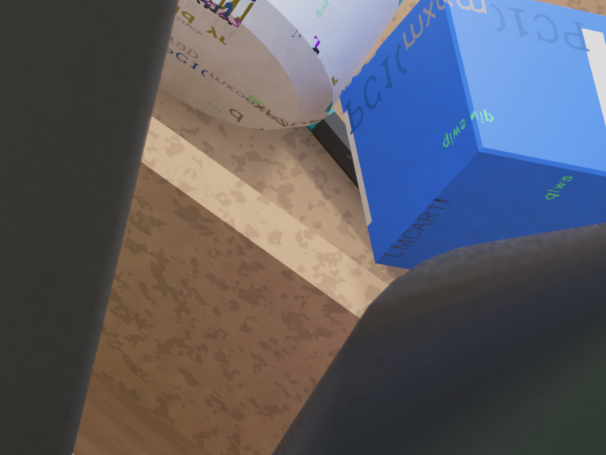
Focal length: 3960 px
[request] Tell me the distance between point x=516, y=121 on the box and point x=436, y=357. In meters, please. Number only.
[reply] 0.244
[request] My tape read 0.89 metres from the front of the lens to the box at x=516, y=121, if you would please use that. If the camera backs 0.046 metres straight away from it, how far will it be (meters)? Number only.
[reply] 0.936
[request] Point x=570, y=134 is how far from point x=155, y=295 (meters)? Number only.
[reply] 0.102
